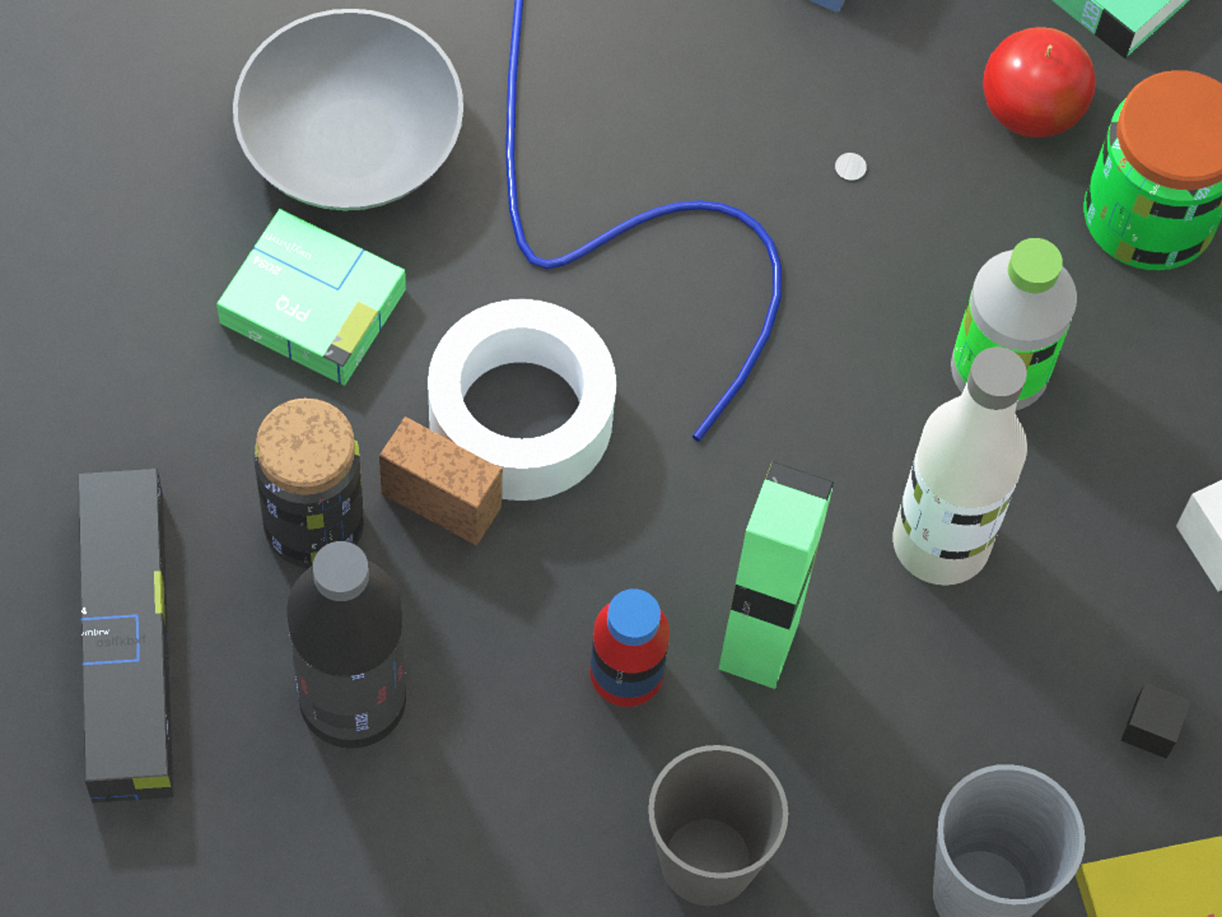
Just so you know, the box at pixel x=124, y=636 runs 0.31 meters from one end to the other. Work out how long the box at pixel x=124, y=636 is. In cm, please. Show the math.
Physical size = 31.0 cm, as given
So the length is 31.0 cm.
